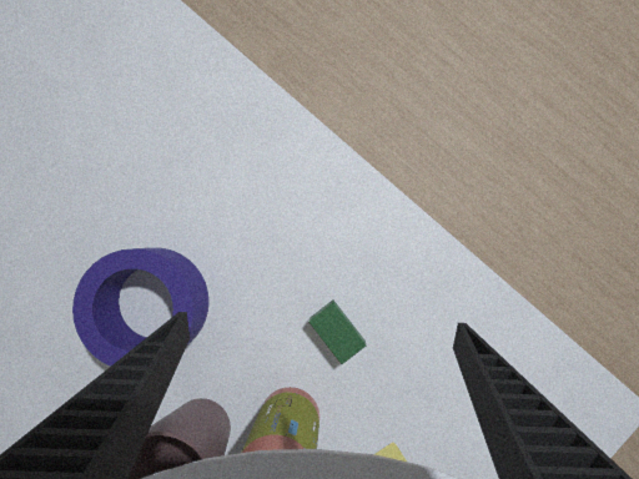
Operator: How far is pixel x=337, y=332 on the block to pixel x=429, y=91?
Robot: 1156 mm
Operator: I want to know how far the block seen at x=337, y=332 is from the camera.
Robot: 406 mm
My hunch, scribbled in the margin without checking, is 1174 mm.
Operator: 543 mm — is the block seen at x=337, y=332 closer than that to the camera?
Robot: Yes
